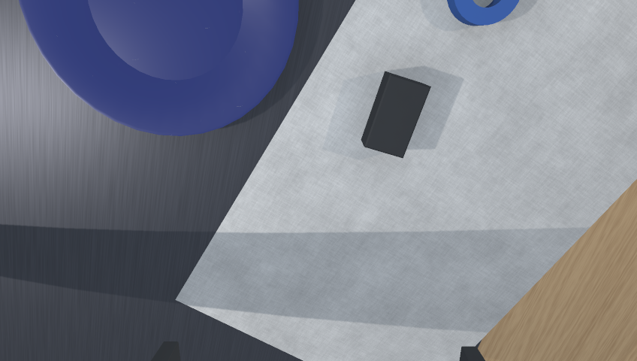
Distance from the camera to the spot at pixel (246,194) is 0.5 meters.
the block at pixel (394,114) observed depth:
0.429 meters
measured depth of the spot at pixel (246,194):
0.5 meters
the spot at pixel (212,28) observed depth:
0.428 meters
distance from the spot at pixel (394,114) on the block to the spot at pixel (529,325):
1.734 meters
